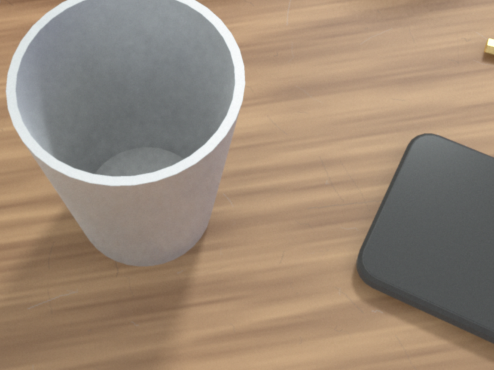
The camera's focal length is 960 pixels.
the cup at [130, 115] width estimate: 7.3 cm
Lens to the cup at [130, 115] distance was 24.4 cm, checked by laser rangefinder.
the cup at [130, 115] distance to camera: 24.4 cm
